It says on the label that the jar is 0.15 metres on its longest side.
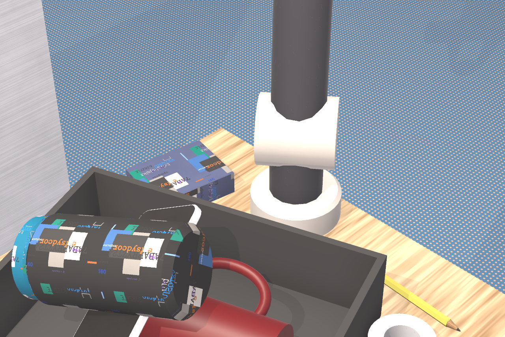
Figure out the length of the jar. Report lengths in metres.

0.15 metres.

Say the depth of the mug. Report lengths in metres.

Roughly 0.749 metres.

